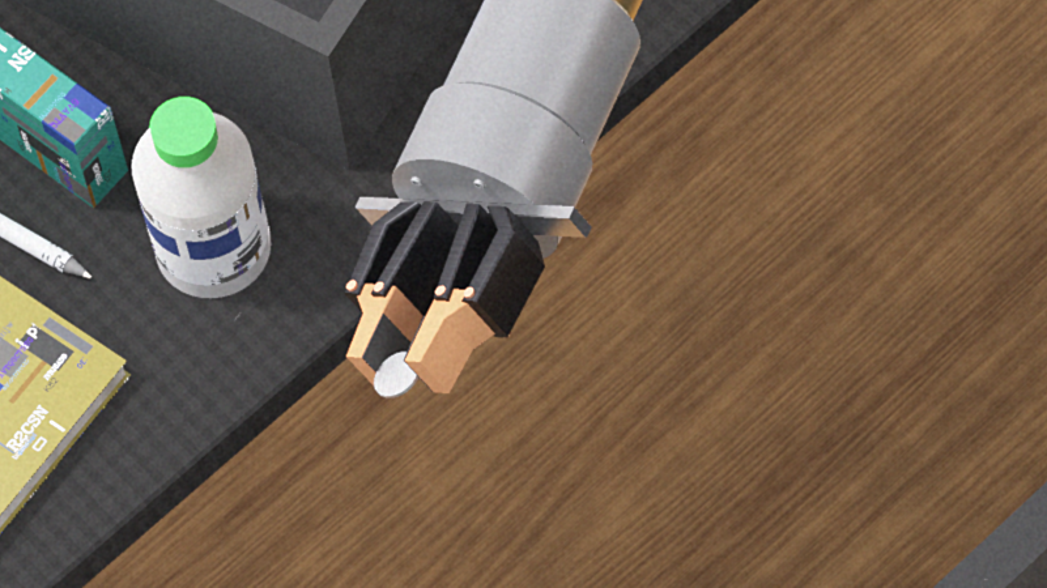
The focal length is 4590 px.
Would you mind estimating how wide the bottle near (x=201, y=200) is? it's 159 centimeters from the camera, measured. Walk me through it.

Distance ≈ 159.0 cm (your figure)
Edges: (143, 211), (258, 182)
Apparent size = √((258 - 143)² + (211 - 182)²) = 119 px
Physical size = distance · apparent size / focal length = 159.0 · 119 / 4590 = 4.1 cm
